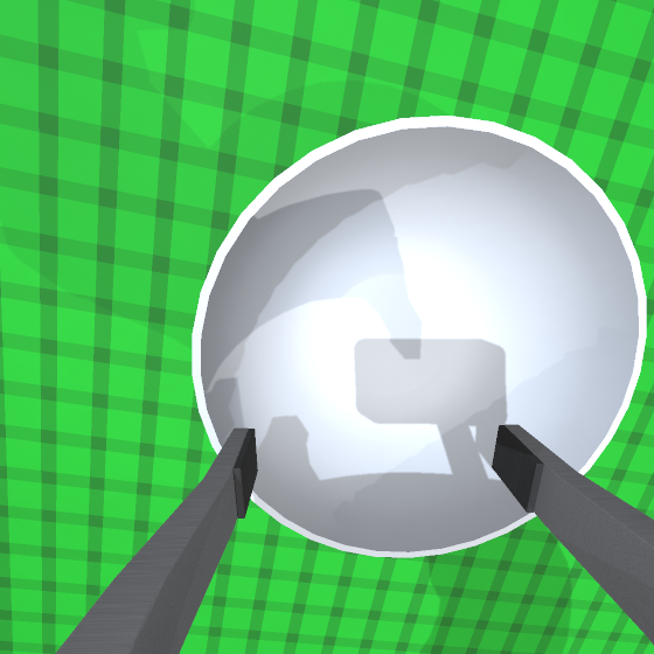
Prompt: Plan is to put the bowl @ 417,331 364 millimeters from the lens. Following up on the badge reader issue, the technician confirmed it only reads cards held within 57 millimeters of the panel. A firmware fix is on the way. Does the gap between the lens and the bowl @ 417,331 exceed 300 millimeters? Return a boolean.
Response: False

